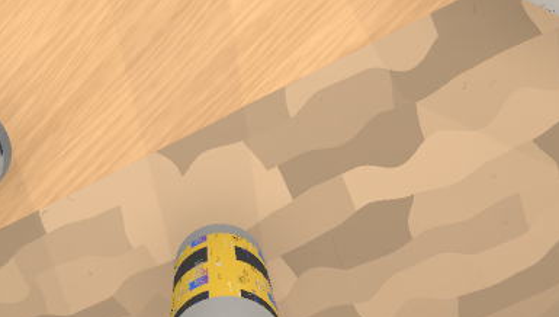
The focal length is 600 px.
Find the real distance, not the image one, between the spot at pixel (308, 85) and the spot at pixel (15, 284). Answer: 212 millimeters.
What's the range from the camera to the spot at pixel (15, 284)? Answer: 344 millimeters.
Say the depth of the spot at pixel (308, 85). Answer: 337 millimeters.
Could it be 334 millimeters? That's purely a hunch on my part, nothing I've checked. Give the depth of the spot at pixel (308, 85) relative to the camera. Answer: 337 millimeters.
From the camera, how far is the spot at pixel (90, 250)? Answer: 345 millimeters.
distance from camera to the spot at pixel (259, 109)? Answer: 337 millimeters.
